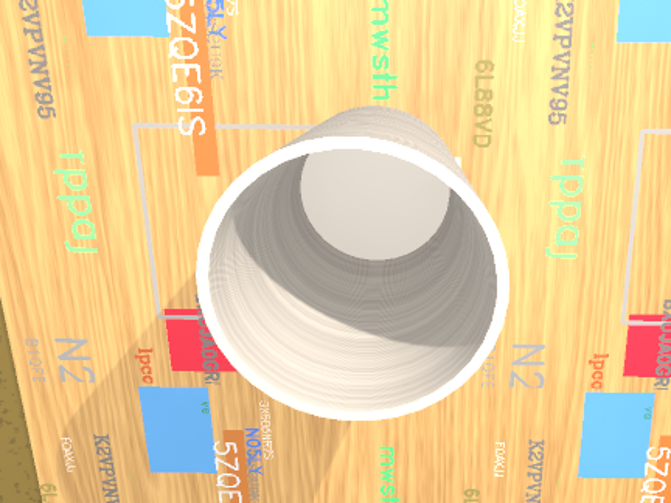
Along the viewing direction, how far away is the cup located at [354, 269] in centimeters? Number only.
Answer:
29.5
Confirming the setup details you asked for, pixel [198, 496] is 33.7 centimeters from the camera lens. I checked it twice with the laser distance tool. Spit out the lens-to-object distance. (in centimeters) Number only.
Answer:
33.7
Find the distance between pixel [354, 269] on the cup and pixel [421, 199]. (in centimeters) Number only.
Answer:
3
